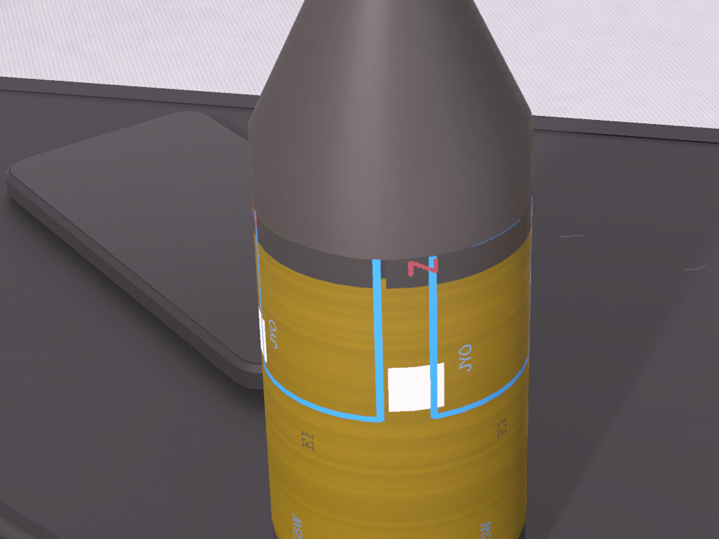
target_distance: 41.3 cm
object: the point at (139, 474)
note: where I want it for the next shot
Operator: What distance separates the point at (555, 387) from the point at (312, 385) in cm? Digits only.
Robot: 12.6
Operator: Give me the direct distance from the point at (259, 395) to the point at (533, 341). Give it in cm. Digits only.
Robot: 7.6
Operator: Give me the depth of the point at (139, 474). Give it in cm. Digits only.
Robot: 45.9
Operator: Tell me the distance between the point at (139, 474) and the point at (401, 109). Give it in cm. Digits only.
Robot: 14.9
